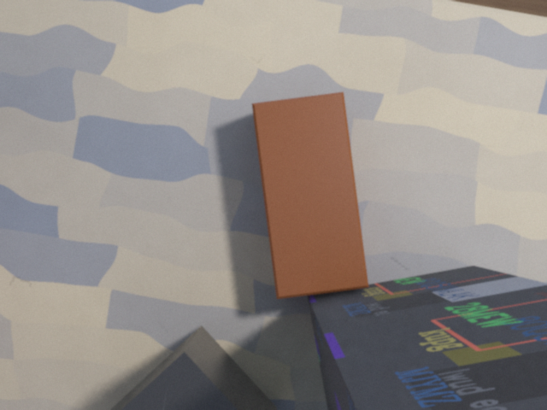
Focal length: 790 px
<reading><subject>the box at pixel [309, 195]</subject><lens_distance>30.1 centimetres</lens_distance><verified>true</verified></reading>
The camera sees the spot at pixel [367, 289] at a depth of 30.9 centimetres.
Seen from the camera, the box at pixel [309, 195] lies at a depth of 30.1 centimetres.
